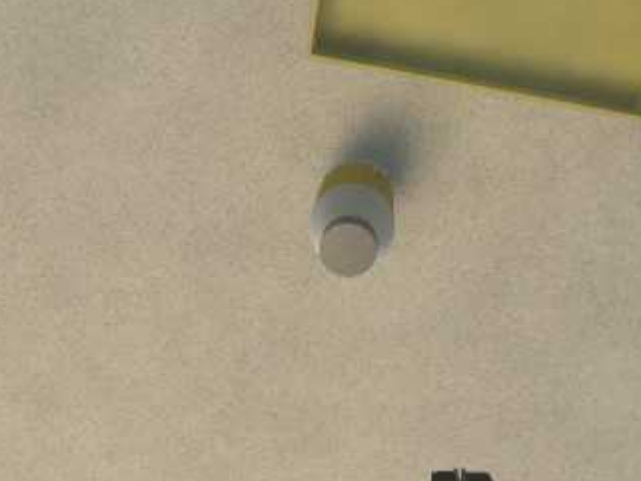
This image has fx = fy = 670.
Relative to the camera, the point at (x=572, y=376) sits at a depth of 0.475 metres.
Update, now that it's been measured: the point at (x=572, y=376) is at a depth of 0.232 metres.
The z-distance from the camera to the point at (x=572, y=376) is 0.232 metres.
